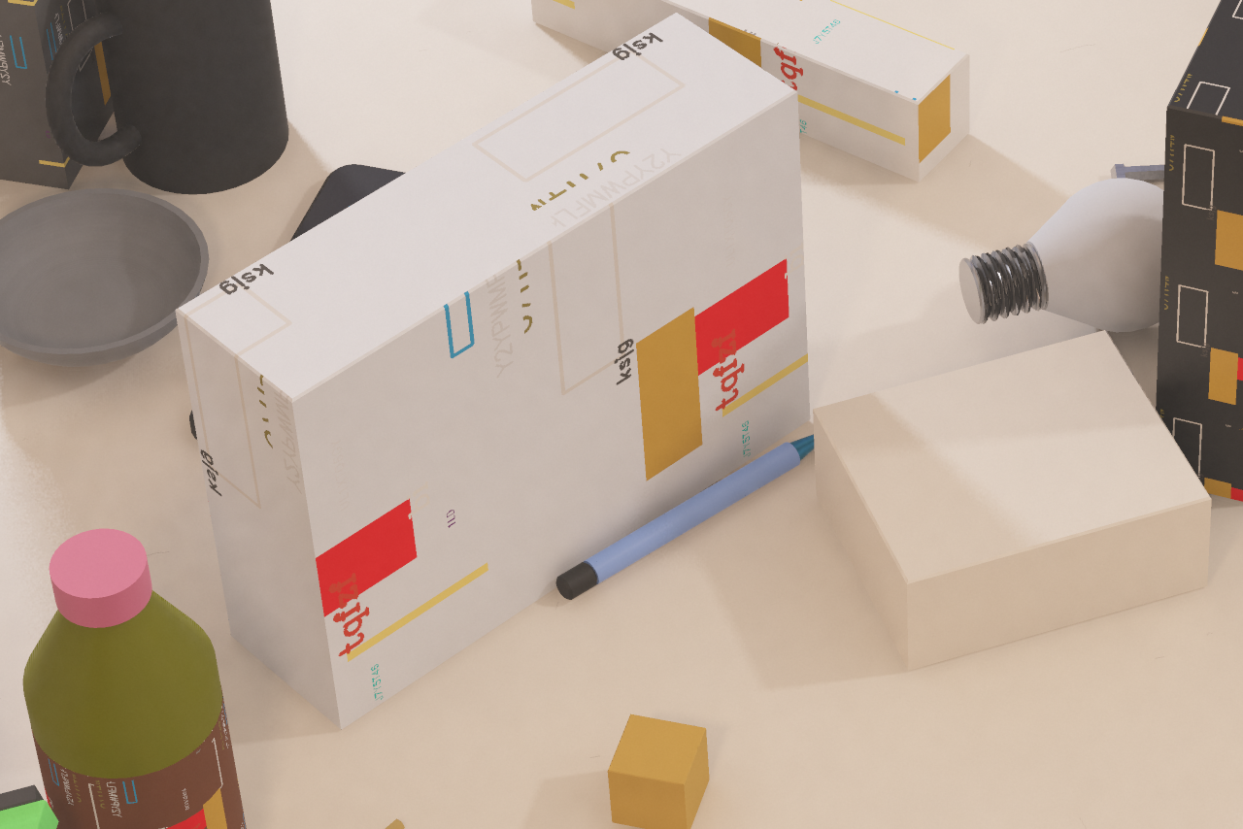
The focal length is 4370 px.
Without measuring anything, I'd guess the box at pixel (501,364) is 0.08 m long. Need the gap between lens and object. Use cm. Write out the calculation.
True span ≈ 23.6 cm
Opposite edges: (216, 544), (801, 197)
Span in the image = sqrt((801 - 216)^2 + (544 - 197)^2) = 680 px
Depth = focal length * true span / span in the image = 4370 * 23.6 / 680 = 151.7 cm
